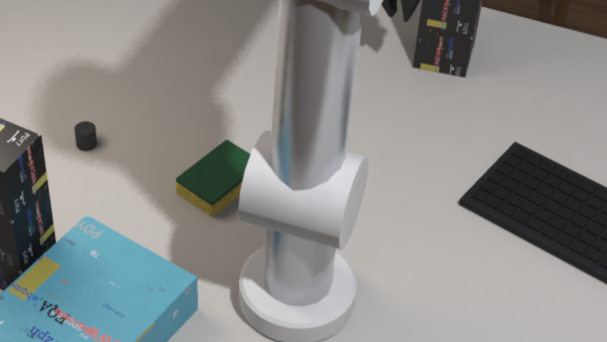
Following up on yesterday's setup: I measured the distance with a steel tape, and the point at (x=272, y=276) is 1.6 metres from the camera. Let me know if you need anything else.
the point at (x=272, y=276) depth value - 1.6 metres
